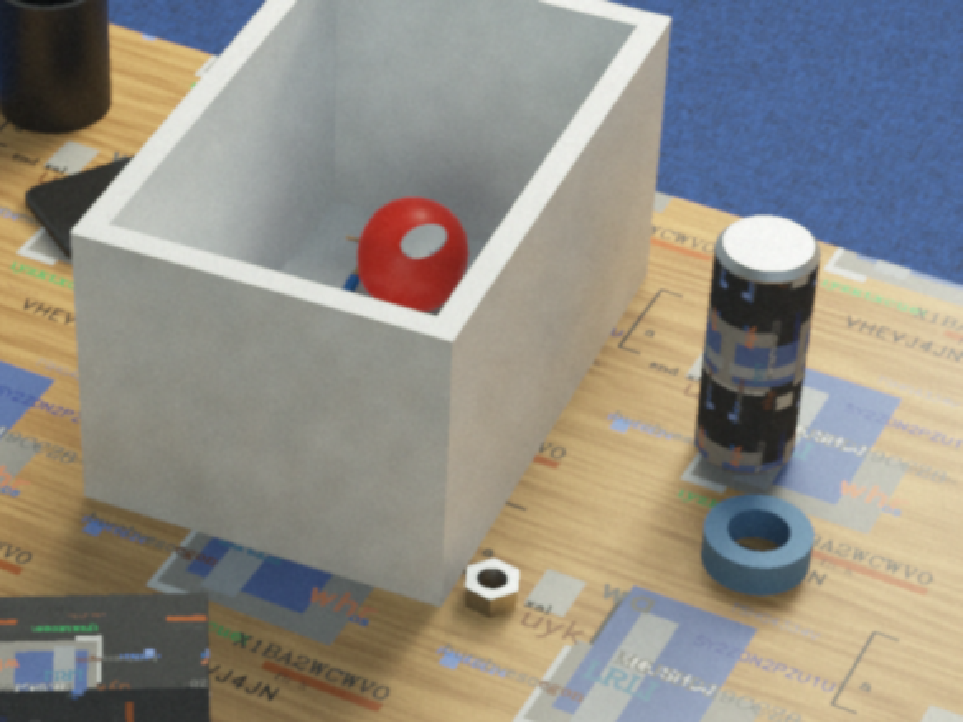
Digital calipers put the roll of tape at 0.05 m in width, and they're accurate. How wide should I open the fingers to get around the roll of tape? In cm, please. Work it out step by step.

Actual span: about 5.0 cm (from the question)
So the width is 5.0 cm.
